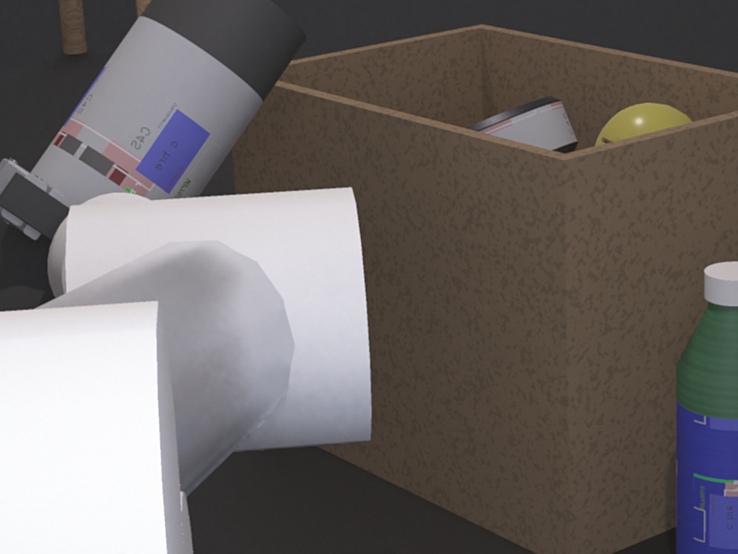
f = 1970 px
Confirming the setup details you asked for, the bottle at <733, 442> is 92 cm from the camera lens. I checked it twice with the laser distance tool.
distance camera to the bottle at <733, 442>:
92 cm
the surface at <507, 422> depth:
100.1 cm
